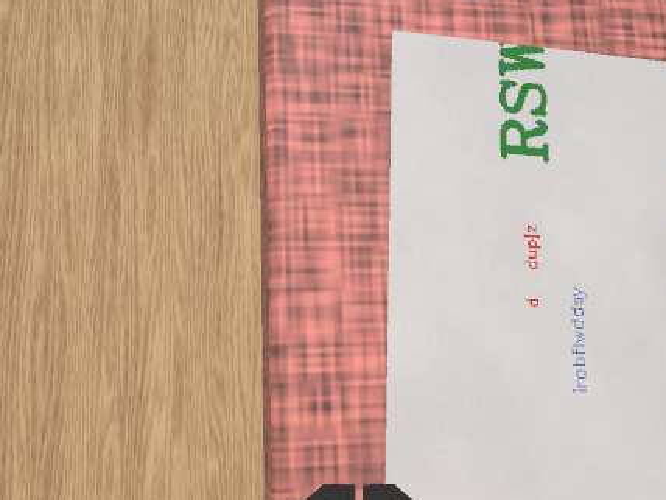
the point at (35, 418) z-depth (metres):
0.815
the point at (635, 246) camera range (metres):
0.195
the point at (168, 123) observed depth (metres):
0.9
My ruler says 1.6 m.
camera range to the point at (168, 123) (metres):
1.6
